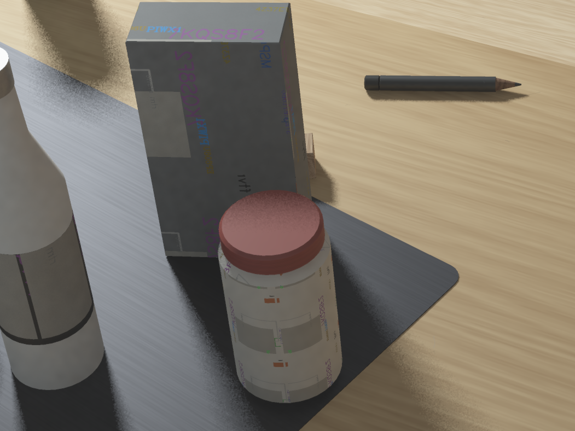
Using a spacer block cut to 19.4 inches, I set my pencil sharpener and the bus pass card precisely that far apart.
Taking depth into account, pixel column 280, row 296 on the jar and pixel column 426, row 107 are 12.5 inches apart.
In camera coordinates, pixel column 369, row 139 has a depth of 48.3 inches.
